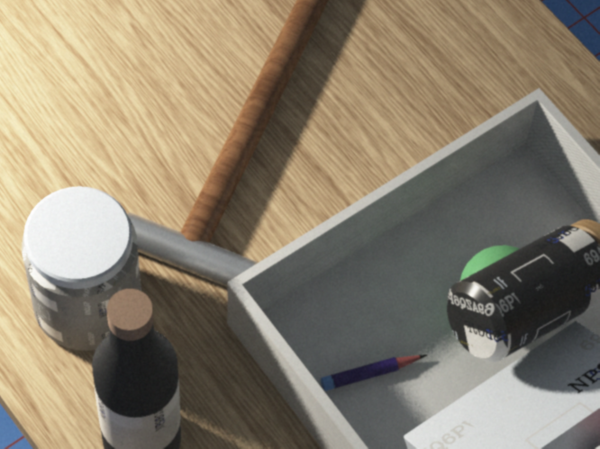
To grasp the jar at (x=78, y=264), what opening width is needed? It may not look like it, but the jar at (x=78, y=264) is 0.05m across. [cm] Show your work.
Physical span = 5.0 cm (your figure)
No estimate is needed, so the answer is 5.0 cm.
